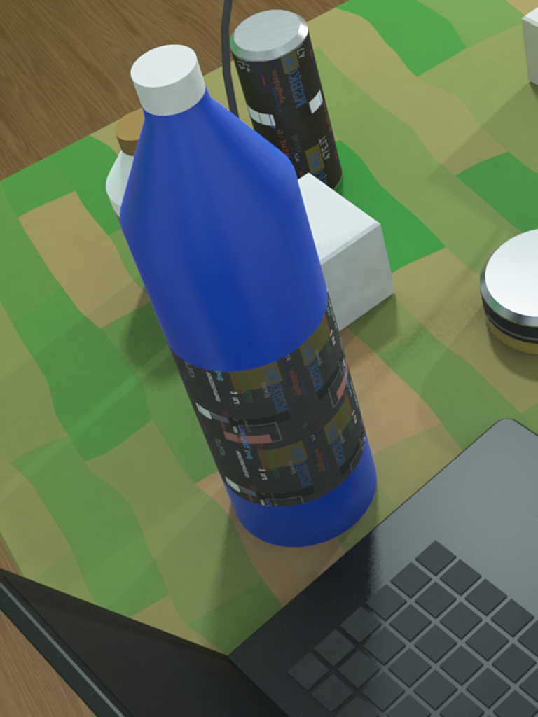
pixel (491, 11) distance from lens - 44.7 inches.
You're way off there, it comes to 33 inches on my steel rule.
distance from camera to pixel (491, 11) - 33 inches.
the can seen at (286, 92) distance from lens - 27.7 inches.
